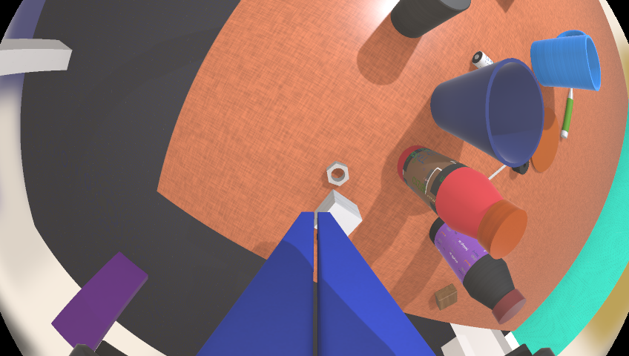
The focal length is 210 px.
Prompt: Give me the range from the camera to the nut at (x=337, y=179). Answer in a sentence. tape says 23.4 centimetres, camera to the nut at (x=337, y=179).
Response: That's 23.4 centimetres.

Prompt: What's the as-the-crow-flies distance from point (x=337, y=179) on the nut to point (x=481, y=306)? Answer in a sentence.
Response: It comes to 51 centimetres.

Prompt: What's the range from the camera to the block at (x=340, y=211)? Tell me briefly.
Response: 21.3 centimetres.

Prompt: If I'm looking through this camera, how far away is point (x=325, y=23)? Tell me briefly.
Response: 18.5 centimetres.

